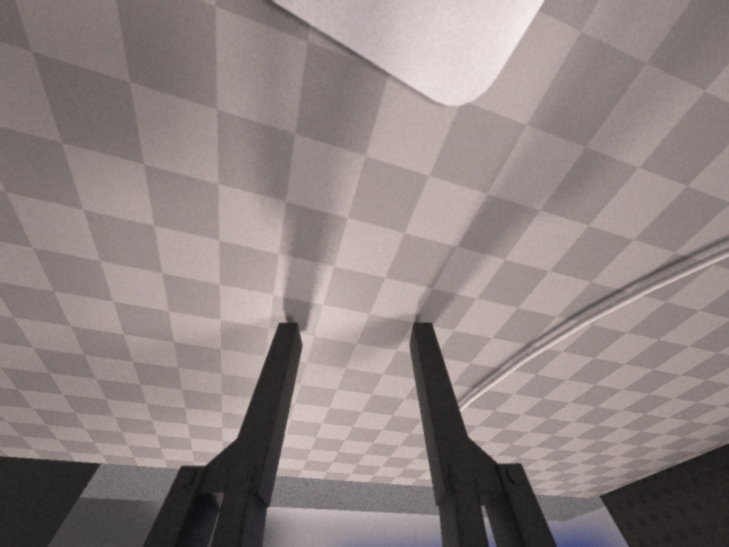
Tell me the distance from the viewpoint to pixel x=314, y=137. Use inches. about 3.3 in
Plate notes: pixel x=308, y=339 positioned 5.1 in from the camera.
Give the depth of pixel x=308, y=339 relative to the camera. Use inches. 5.1 in
